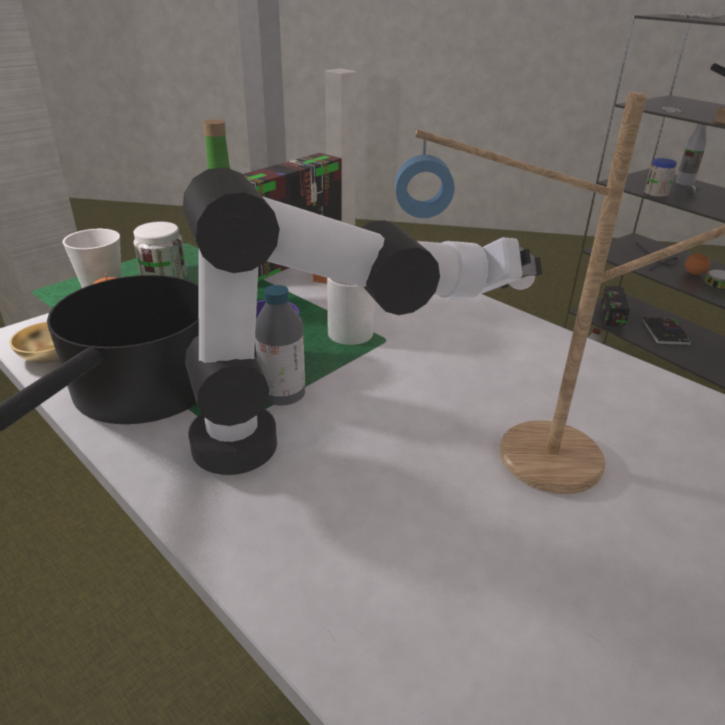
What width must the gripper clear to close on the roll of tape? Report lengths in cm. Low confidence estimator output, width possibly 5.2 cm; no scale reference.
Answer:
Around 5.1 centimeters, I'd say.
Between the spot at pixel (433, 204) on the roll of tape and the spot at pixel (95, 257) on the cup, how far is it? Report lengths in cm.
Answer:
I get 69 centimeters.
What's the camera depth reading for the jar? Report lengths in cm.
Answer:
Somewhere near 107.5 centimeters.
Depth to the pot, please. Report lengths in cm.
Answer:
74.5 centimeters from the camera.
